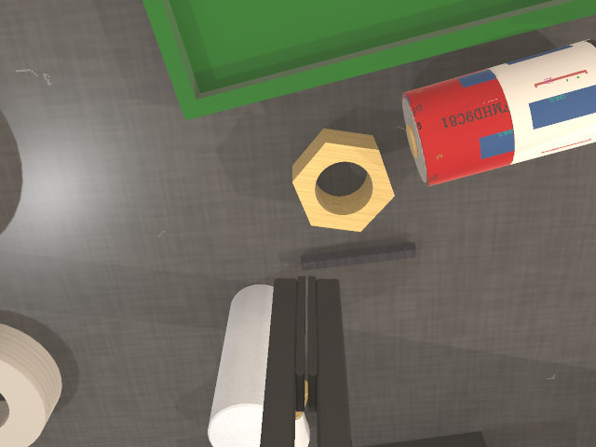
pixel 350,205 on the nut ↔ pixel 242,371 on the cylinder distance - 2.8 inches
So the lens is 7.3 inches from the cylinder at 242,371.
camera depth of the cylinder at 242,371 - 7.3 inches
